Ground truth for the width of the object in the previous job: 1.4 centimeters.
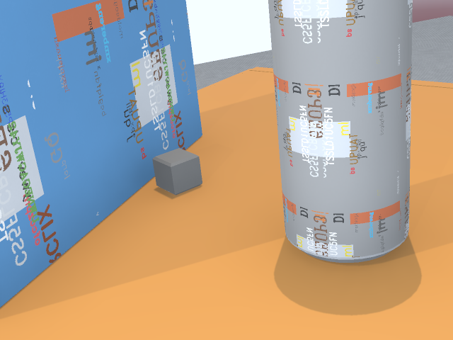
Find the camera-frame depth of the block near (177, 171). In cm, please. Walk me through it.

Physical span ≈ 2.5 cm
Edge pixels: (155, 175), (199, 168)
Apparent span = √((199 - 155)² + (175 - 168)²) = 45 px
Focal length ≈ 610 px
Depth = focal length × physical span / apparent span = 610 × 2.5 / 45 = 33.9 cm
